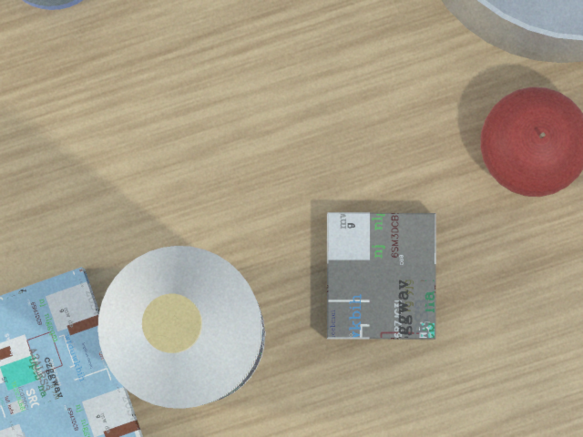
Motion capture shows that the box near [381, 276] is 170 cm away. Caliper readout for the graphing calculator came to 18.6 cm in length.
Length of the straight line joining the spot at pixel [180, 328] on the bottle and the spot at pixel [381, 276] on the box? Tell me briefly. It comes to 37.6 cm.
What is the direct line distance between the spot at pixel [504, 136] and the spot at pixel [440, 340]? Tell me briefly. 17.5 cm
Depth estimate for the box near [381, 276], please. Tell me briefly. The camera is 170 cm from the box near [381, 276].
